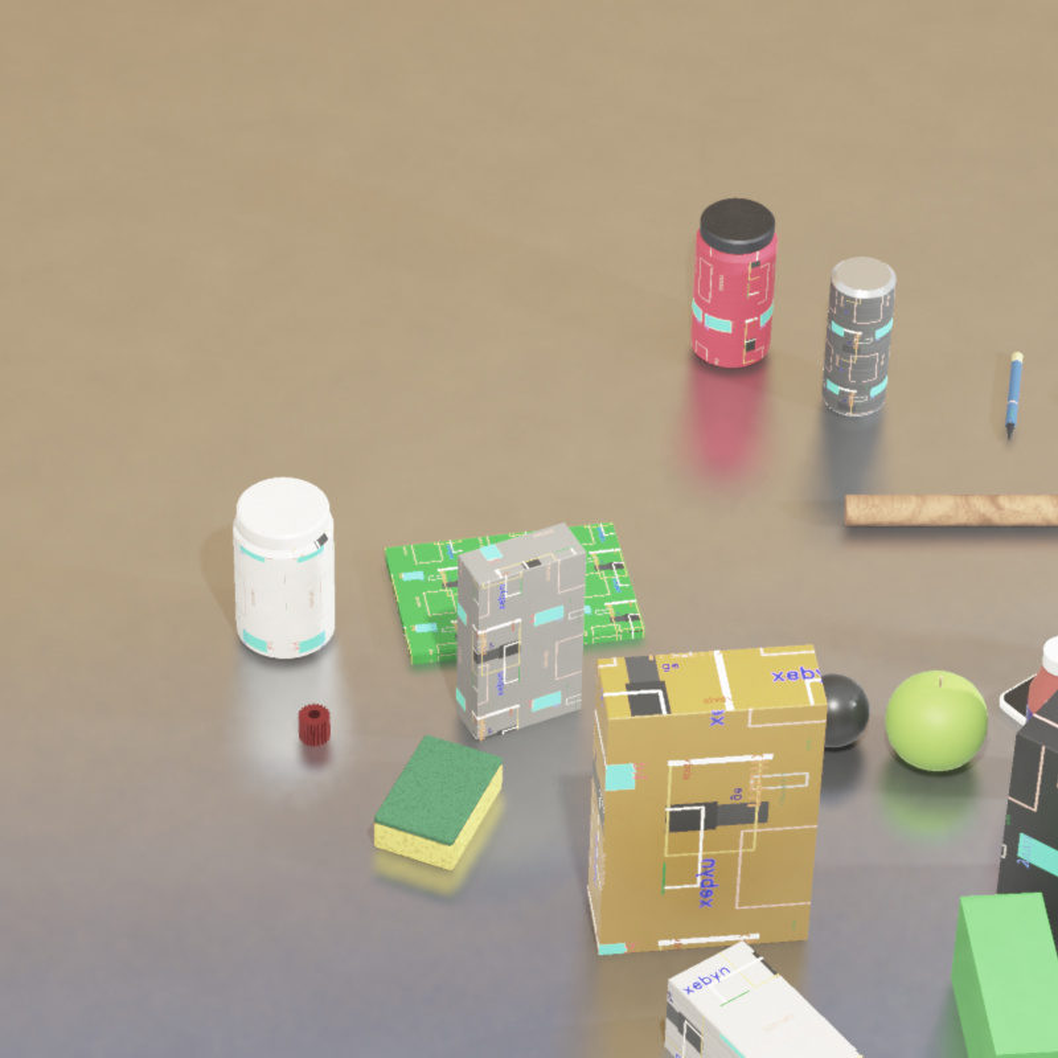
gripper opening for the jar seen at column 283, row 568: 0.08 m
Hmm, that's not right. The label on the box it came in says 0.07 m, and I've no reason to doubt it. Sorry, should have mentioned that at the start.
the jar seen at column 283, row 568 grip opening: 0.07 m
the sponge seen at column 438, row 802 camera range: 3.06 m
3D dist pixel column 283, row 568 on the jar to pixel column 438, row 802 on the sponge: 0.21 m
